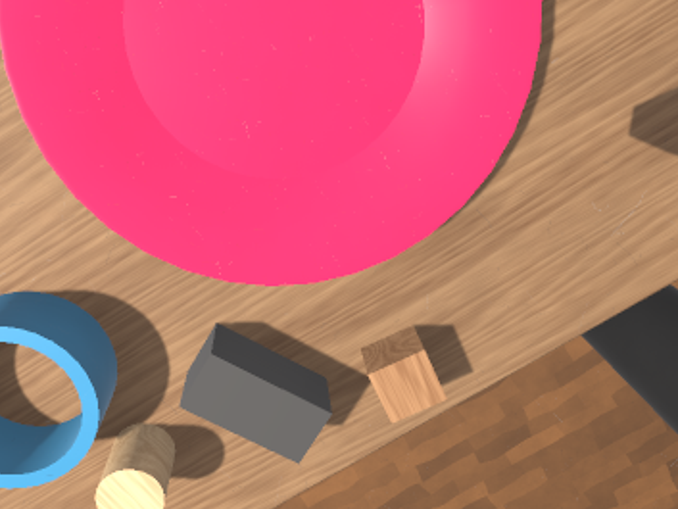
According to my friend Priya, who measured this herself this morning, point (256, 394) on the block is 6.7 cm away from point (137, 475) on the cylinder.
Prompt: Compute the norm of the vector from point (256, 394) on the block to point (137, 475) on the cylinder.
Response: 6.7 cm

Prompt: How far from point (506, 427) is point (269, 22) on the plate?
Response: approximately 98.4 cm

